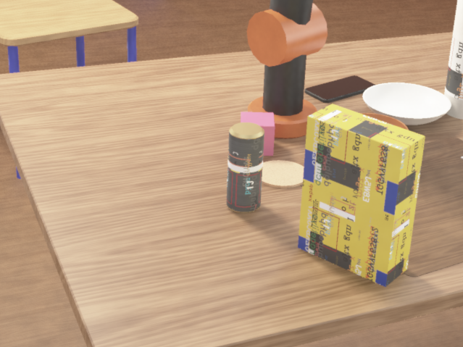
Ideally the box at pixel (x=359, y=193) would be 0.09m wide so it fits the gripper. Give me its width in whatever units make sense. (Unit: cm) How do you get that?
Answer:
Distance ≈ 131.4 cm
Opposite edges: (302, 187), (415, 202)
Size in the image = √((415 - 302)² + (202 - 187)²) = 114 px
Focal length ≈ 950 px
Real size = distance · size in the image / focal length = 131.4 · 114 / 950 = 15.8 cm
